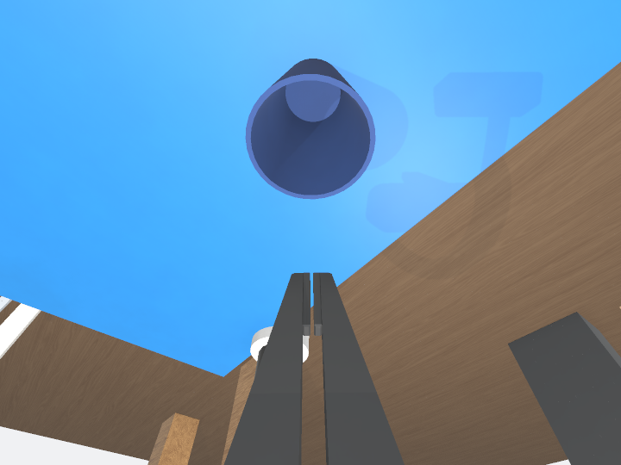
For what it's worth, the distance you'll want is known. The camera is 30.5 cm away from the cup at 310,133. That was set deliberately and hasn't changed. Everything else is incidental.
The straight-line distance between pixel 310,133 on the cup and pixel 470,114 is 16.4 cm.
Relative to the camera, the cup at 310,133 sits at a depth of 30.5 cm.
